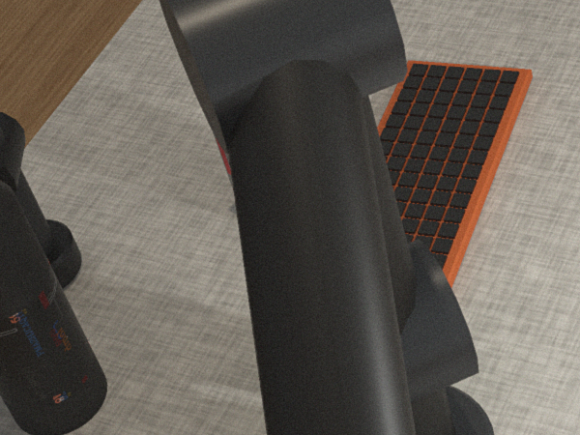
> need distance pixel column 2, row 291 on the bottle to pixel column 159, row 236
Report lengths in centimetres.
About 29.4 cm
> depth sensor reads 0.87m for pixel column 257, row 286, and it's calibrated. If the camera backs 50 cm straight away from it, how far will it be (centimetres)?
137 cm
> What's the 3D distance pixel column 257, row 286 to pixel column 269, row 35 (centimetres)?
About 14.3 cm
